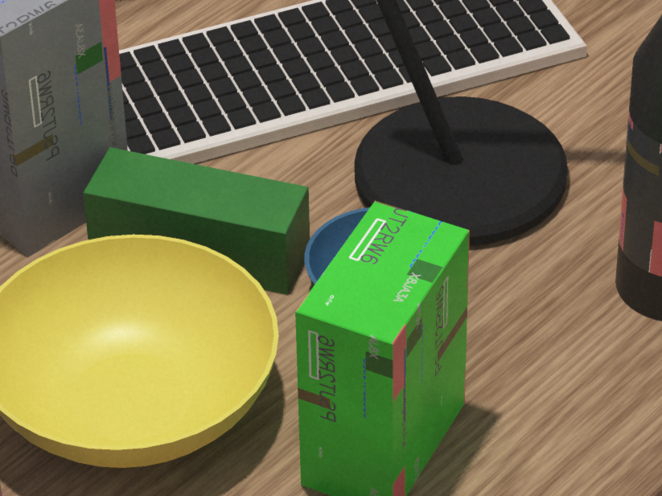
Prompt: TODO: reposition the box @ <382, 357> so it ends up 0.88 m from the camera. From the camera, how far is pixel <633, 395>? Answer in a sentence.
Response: The distance between the lens and pixel <633, 395> is 1.71 m.

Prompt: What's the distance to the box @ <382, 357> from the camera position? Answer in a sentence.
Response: The distance from the camera to the box @ <382, 357> is 1.54 m.

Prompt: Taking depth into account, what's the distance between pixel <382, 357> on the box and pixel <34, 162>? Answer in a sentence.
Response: Taking depth into account, pixel <382, 357> on the box and pixel <34, 162> are 0.34 m apart.

